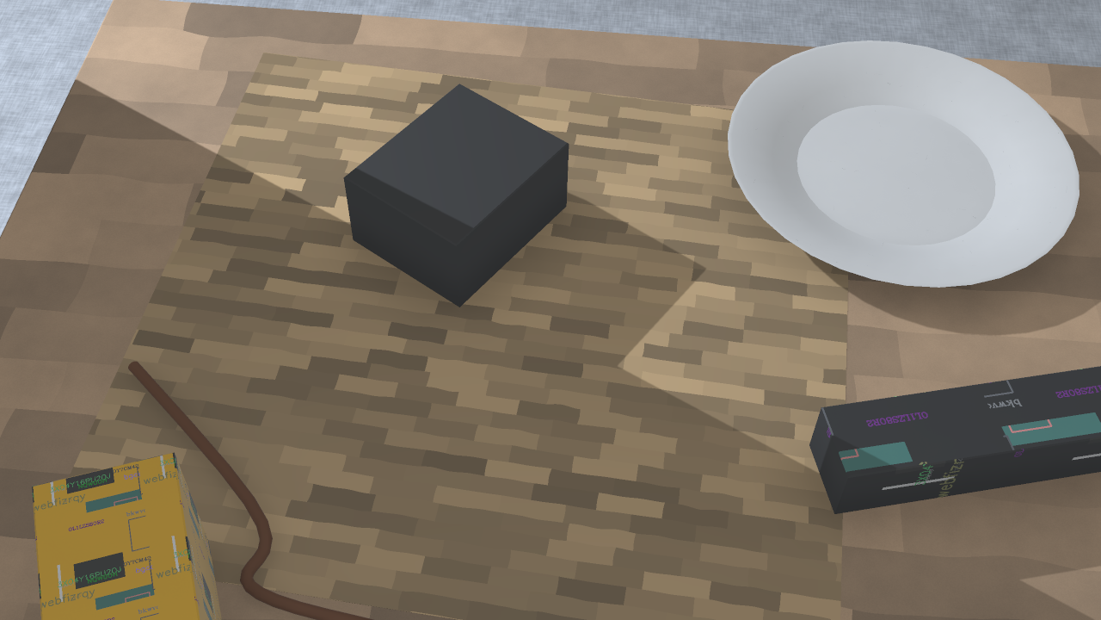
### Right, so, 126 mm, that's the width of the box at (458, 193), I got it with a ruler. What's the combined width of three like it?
That comes to 378 mm.

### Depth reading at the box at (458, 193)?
783 mm from the camera.

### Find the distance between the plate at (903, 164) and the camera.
883 mm from the camera.

